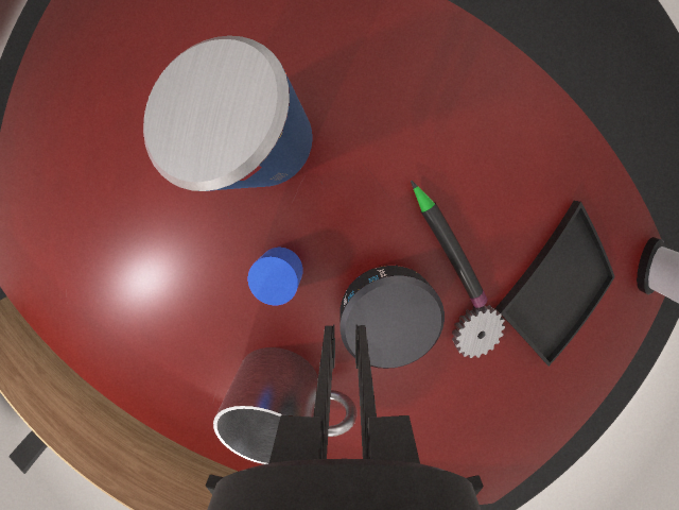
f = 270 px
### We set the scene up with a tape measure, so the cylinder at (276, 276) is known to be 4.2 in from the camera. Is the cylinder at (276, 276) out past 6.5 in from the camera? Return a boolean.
False

